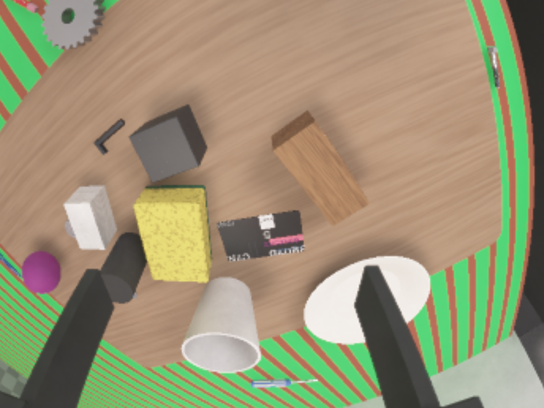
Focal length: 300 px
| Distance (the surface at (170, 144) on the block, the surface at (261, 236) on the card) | 5.6in. |
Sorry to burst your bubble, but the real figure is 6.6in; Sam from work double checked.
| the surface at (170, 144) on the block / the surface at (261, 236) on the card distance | 6.6in. |
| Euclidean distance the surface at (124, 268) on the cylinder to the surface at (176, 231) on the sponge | 3.1in. |
